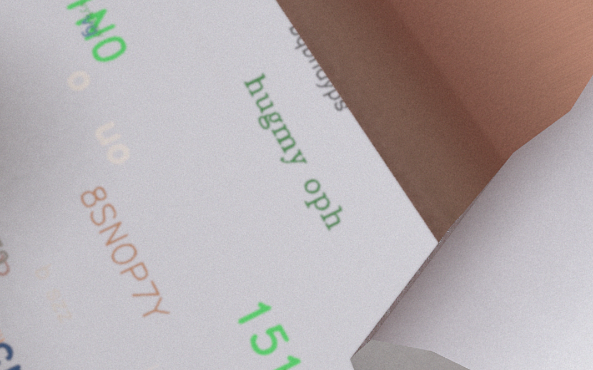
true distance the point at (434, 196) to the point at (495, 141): 24 millimetres
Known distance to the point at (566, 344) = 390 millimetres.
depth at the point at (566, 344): 390 millimetres
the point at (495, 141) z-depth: 437 millimetres
